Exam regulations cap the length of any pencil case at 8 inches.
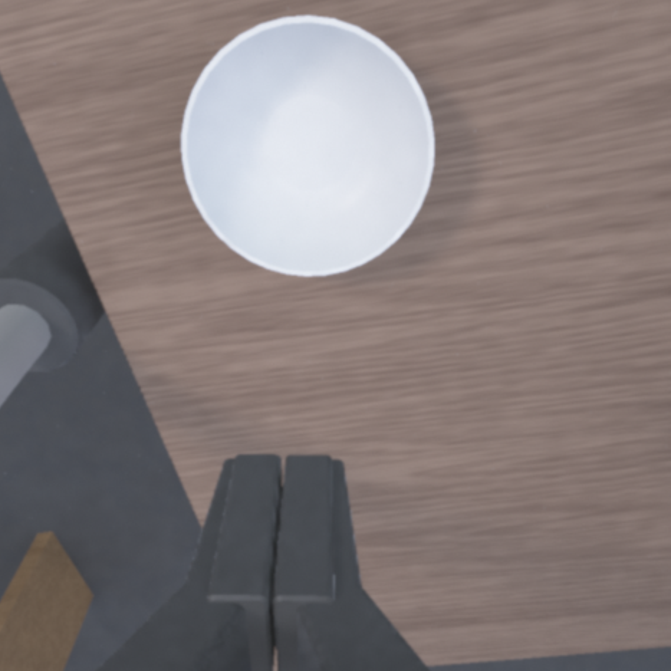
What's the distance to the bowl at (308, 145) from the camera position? 16 inches
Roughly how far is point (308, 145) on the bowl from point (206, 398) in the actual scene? 10 inches
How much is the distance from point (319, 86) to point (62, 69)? 7 inches
